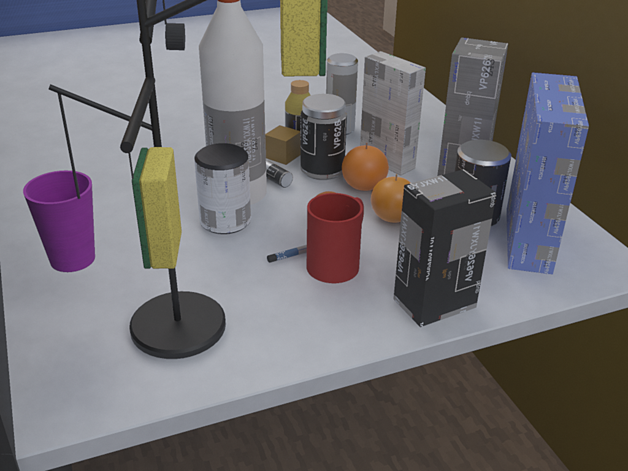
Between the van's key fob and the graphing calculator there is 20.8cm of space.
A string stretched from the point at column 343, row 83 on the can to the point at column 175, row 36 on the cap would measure 46.2cm.
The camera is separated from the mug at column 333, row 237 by 92.9cm.
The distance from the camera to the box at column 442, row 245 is 84.2cm.
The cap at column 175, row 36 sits 85.1cm from the camera.
